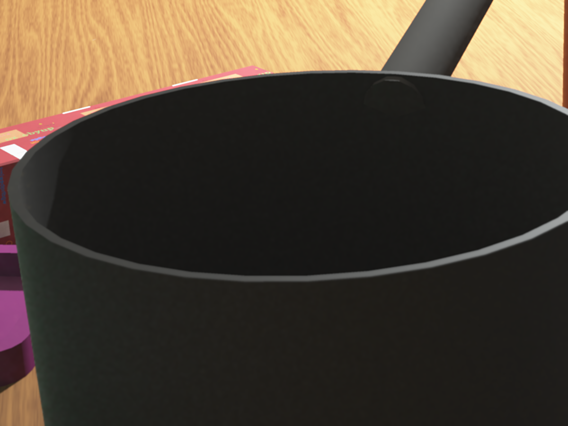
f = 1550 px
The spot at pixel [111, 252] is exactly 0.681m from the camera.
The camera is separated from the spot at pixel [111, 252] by 0.681m.
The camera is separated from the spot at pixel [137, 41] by 1.251m.
